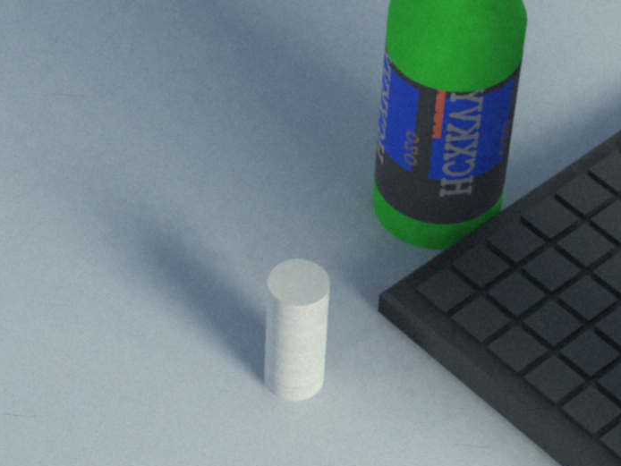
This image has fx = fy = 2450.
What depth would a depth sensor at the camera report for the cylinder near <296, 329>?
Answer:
880 millimetres.
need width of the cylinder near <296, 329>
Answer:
22 millimetres.
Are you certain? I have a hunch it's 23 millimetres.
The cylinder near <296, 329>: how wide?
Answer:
22 millimetres.
